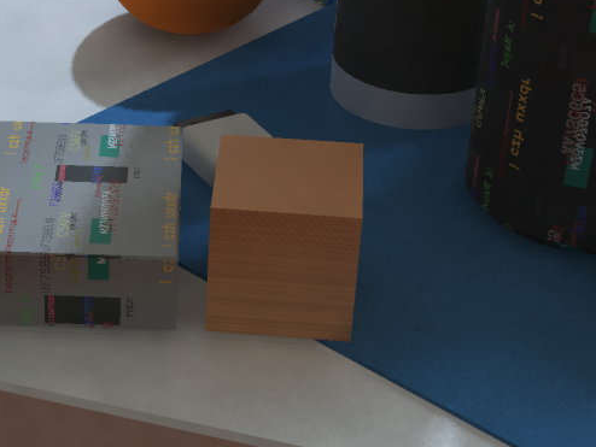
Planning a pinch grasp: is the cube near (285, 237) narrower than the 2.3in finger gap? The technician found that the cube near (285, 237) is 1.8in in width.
yep
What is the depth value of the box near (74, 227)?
about 22.4in
